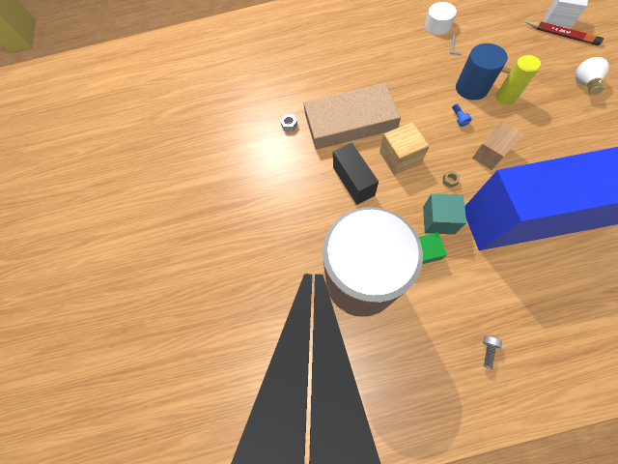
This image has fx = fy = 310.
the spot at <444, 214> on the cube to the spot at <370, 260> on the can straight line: 13.6cm
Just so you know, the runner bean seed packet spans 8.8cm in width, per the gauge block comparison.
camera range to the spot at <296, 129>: 40.9cm
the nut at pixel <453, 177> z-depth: 36.3cm
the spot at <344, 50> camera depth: 45.3cm
